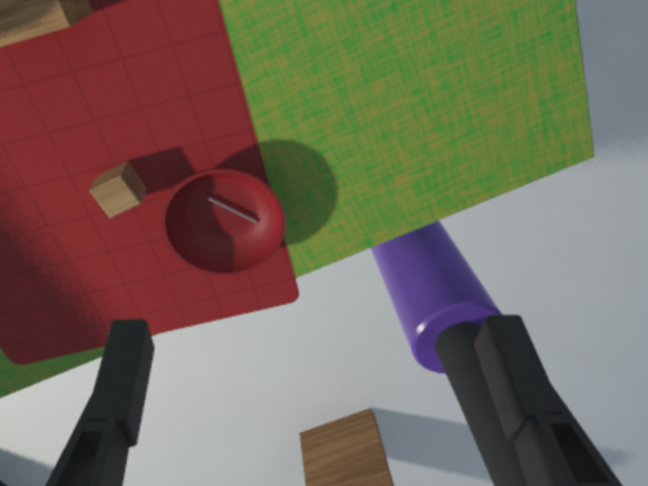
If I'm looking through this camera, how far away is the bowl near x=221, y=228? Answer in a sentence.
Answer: I'd estimate 40.4 centimetres.
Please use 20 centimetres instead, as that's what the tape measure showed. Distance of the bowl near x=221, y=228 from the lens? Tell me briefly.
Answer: Depth: 20 centimetres.
